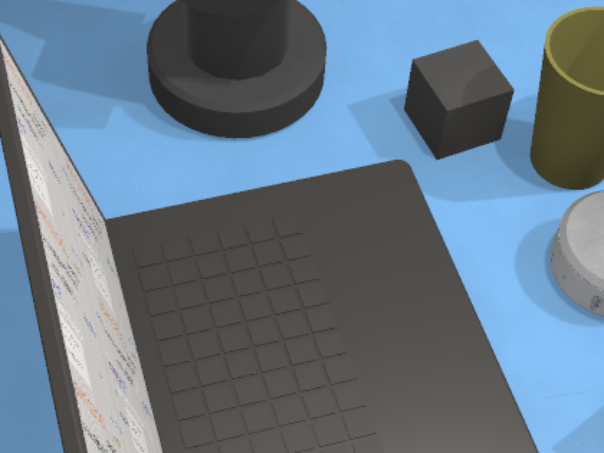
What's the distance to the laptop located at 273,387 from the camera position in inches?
Approximately 28.8 inches.
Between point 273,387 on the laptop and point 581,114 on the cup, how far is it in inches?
Approximately 10.3 inches.
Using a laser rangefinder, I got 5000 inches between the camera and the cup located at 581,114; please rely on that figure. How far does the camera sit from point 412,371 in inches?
Approximately 29.3 inches.
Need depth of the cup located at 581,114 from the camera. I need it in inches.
Roughly 30.7 inches. The 5000 inches figure must have the wrong number or unit.
